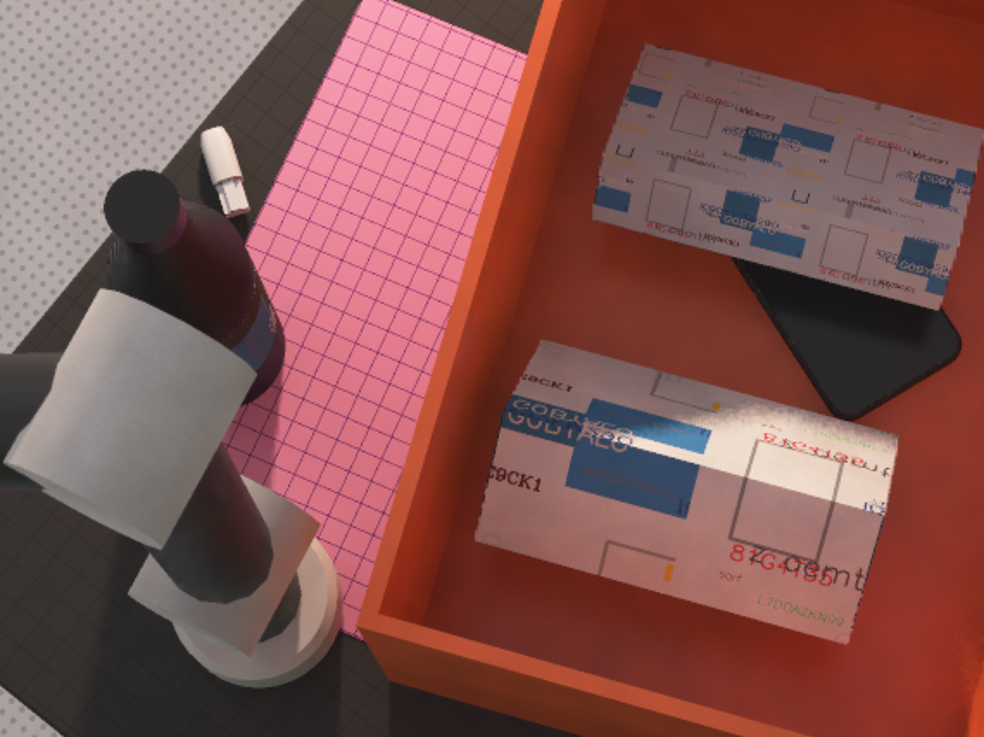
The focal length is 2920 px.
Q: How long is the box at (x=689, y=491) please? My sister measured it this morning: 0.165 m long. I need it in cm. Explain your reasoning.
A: Physical size ≈ 16.5 cm (as stated)
No estimate is needed, so the answer is 16.5 cm.
